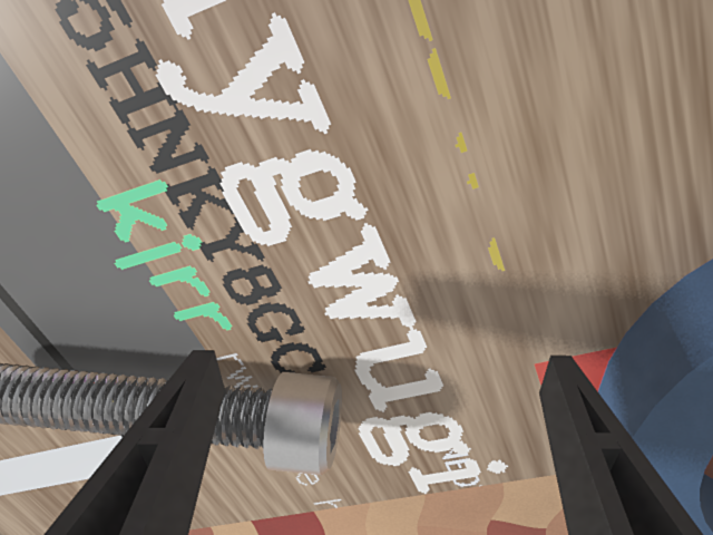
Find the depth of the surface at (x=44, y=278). approximately 5.9 inches
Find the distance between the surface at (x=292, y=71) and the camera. approximately 4.4 inches
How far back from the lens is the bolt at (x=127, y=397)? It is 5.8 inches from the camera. 5.8 inches
